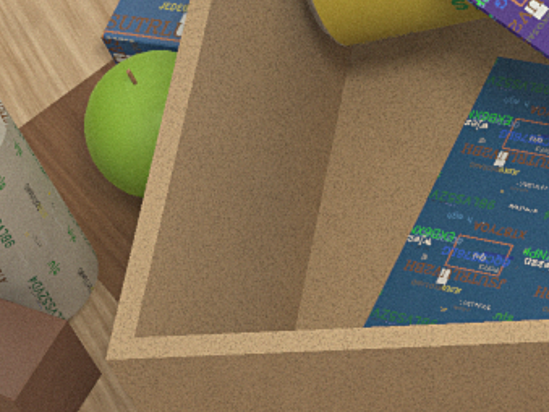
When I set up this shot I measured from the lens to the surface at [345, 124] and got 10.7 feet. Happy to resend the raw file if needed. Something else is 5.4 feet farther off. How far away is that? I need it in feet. 16.1 feet
